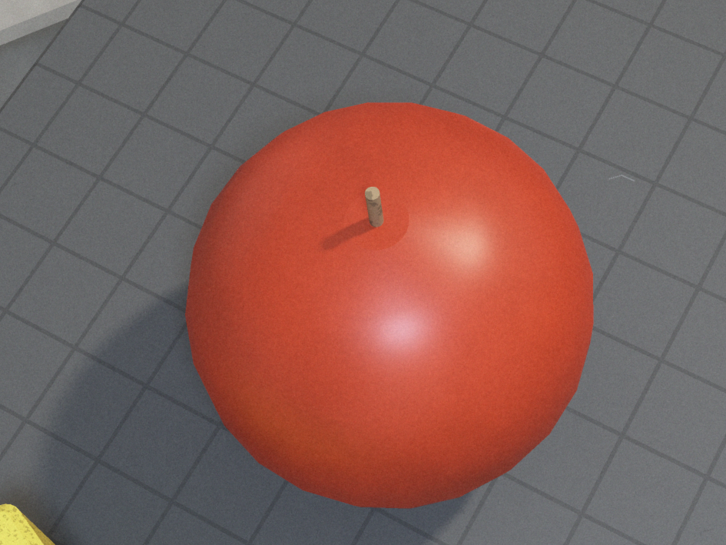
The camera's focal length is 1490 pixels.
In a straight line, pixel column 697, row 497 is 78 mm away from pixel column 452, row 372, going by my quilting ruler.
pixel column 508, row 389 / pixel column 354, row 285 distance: 32 mm
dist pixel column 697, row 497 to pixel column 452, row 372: 78 mm
